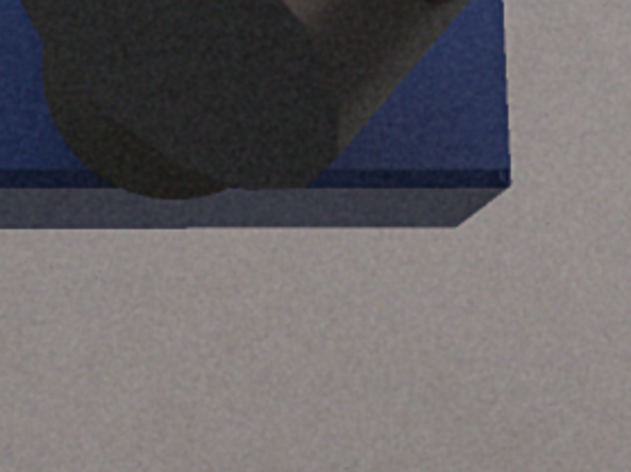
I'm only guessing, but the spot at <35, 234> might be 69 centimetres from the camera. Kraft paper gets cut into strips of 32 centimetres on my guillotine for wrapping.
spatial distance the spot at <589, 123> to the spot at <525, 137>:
1.7 centimetres
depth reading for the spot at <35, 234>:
89.5 centimetres
